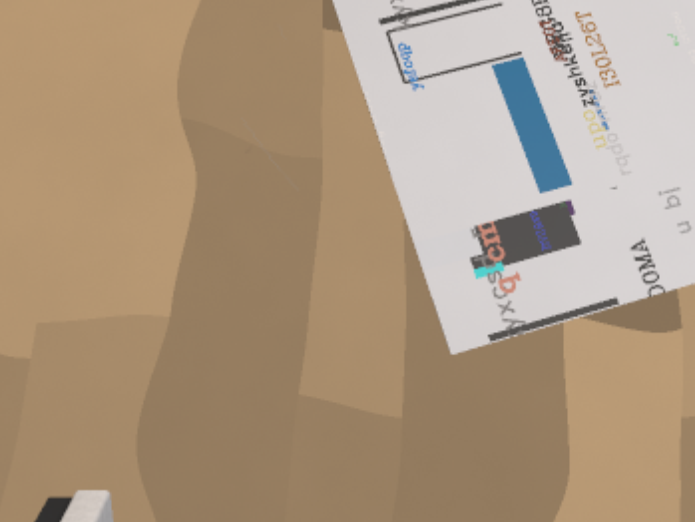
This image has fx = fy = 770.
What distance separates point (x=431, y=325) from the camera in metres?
0.238 m.
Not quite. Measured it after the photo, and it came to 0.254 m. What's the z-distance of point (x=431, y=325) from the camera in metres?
0.254 m.
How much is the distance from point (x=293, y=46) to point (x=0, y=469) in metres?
0.171 m.
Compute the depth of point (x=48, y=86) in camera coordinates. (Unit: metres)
0.266 m.
